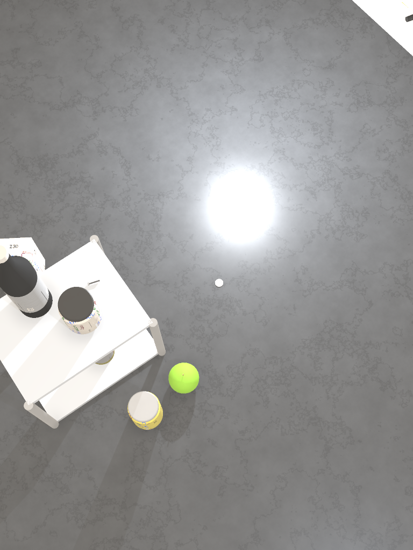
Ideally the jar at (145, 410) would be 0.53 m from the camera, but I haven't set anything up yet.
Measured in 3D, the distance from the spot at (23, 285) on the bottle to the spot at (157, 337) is 0.38 m.
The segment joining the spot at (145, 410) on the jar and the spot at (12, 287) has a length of 0.46 m.
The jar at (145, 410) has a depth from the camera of 1.76 m.
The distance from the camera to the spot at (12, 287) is 1.49 m.
